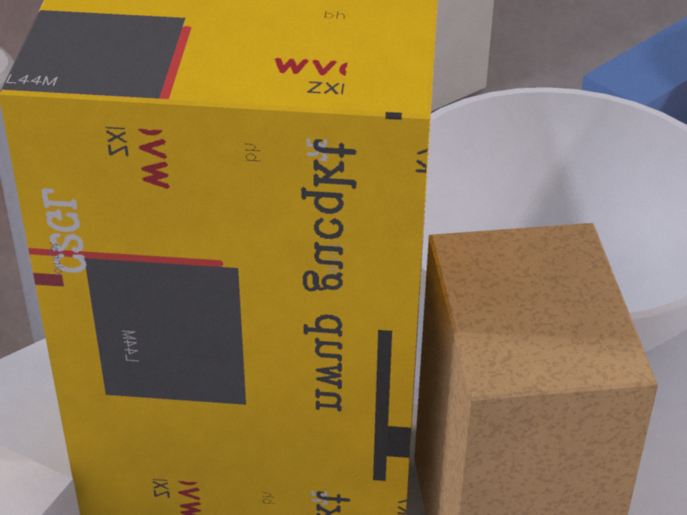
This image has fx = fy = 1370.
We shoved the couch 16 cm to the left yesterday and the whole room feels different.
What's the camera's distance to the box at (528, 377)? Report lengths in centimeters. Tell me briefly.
The box at (528, 377) sits about 33.3 cm away.
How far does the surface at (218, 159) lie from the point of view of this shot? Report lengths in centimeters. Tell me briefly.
Estimated at 31.4 cm.
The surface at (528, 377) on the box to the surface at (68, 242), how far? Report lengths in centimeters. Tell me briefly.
Roughly 11.7 cm in a straight line.
